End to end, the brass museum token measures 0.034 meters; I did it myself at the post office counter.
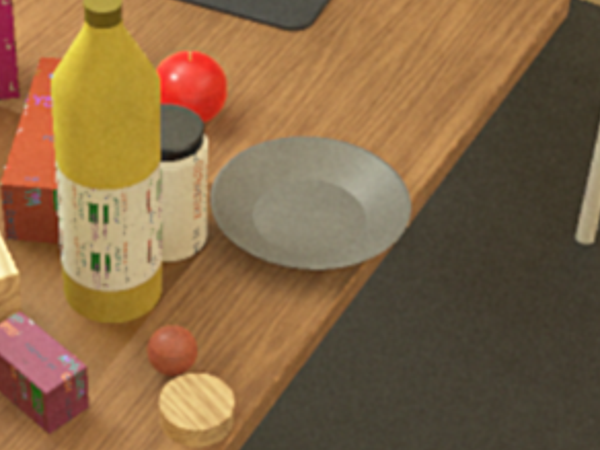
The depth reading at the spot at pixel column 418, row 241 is 2.6 meters.
